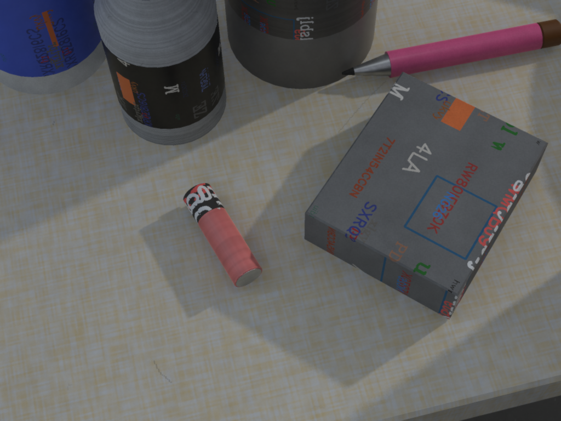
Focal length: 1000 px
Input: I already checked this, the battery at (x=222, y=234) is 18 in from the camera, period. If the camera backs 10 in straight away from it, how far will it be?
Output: 28 in.
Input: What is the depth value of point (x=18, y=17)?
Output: 18 in.
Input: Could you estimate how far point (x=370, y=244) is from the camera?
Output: 17.3 in.
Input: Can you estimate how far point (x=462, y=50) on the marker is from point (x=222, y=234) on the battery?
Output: 6.2 in.
